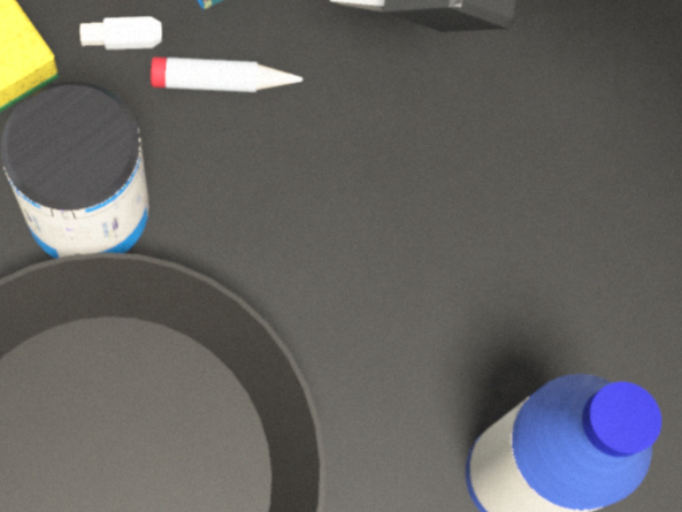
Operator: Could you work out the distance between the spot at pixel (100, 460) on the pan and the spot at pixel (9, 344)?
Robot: 3.4 inches
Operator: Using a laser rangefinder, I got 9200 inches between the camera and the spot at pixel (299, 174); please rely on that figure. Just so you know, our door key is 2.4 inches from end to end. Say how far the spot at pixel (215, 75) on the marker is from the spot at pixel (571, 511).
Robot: 13.1 inches
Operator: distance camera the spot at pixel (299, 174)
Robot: 9200 inches can't be right. It looks like about 30.6 inches.
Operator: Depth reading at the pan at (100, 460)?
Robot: 28 inches
